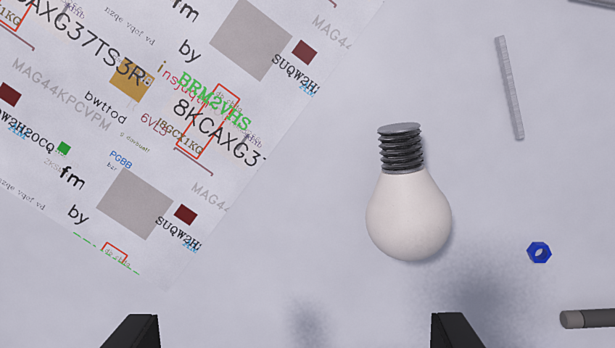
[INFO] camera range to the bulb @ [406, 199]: 26.6 cm
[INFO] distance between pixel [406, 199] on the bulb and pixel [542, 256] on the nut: 12.5 cm
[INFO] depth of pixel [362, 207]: 31.4 cm
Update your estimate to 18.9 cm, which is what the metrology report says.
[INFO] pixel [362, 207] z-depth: 18.9 cm
